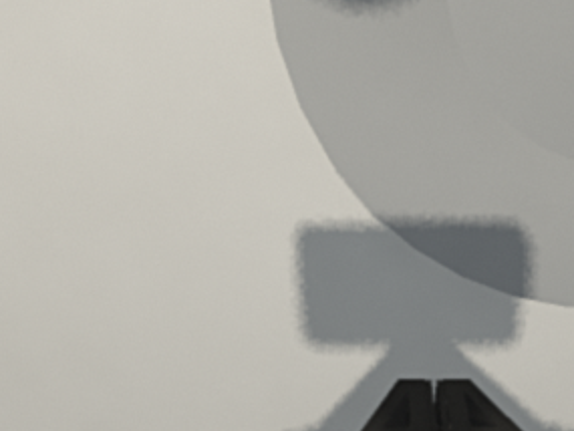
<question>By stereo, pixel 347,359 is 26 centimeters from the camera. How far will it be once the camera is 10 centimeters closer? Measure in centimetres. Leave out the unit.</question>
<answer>16</answer>
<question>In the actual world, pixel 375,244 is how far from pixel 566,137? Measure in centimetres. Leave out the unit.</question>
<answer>8.5</answer>
